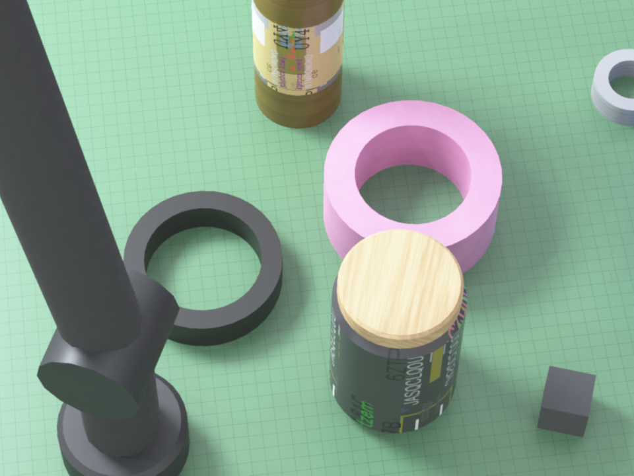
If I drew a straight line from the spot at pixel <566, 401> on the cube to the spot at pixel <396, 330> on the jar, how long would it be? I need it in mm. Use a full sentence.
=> Taking depth into account, the spot at pixel <566, 401> on the cube and the spot at pixel <396, 330> on the jar are 146 mm apart.
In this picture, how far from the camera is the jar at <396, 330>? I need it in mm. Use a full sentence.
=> The jar at <396, 330> is at a depth of 1228 mm.
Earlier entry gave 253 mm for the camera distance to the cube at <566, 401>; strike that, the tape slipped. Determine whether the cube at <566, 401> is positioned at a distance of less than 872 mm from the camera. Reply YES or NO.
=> NO.
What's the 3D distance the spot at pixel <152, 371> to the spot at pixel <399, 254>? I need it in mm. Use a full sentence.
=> As the crow flies, the spot at pixel <152, 371> to the spot at pixel <399, 254> is 165 mm.
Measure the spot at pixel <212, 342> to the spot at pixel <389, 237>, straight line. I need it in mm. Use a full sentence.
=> In the real scene, the spot at pixel <212, 342> and the spot at pixel <389, 237> are separated by 164 mm, point to point.
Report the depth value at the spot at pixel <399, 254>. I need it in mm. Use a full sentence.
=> In camera coordinates, the spot at pixel <399, 254> has a depth of 1254 mm.
